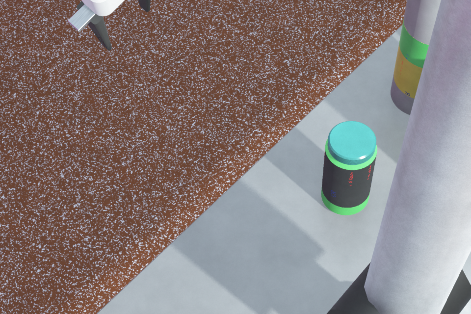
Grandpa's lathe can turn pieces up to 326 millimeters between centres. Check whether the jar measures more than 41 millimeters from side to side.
Yes
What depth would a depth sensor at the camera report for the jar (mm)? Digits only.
1013
